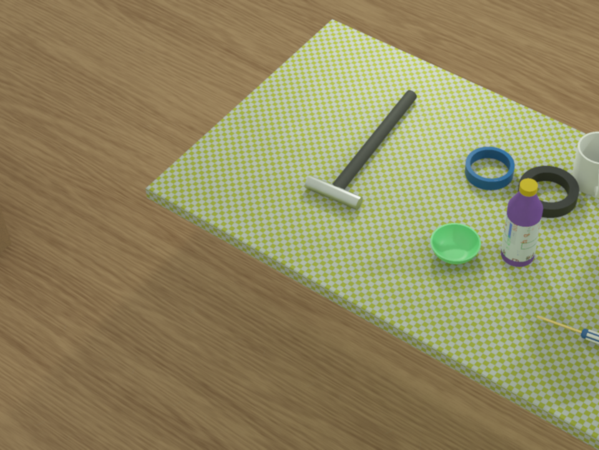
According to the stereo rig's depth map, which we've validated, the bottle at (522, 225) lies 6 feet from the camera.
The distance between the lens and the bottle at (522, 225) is 6 feet.
